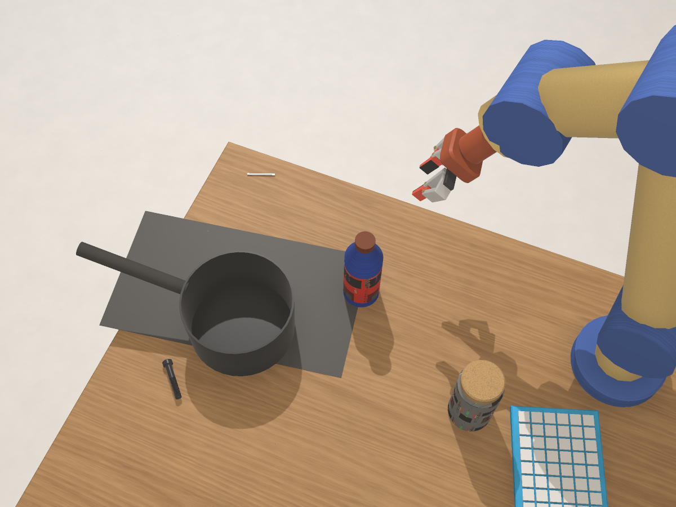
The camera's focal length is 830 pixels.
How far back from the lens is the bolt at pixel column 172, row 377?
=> That's 125.5 centimetres.
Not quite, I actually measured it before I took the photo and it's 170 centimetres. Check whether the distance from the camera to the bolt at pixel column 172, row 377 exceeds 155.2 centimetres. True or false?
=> true
